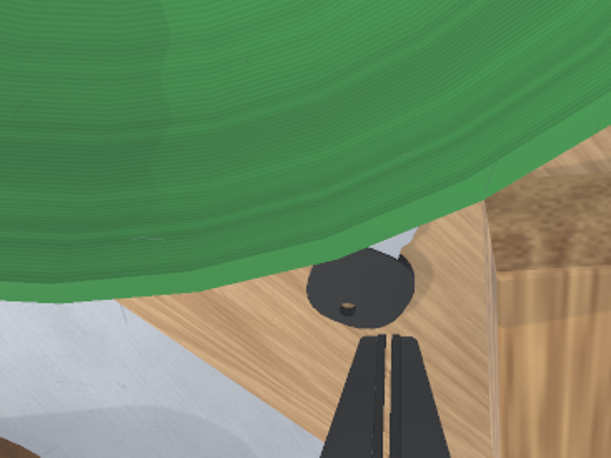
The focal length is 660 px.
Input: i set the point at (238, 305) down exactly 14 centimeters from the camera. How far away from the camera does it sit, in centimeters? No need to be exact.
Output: 14
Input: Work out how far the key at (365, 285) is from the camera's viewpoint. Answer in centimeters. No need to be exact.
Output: 13
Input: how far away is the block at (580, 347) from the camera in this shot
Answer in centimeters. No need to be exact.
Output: 10
